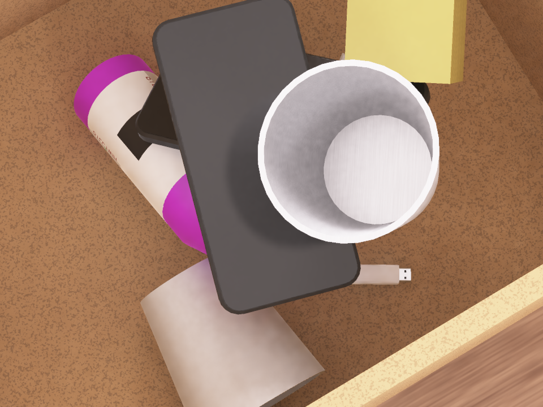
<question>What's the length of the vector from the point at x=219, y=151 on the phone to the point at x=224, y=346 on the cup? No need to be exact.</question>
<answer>about 11 cm</answer>
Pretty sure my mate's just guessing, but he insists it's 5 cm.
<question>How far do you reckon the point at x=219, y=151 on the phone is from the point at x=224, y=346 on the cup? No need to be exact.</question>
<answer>about 11 cm</answer>
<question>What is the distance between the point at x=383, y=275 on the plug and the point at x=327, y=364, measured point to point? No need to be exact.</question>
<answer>about 6 cm</answer>
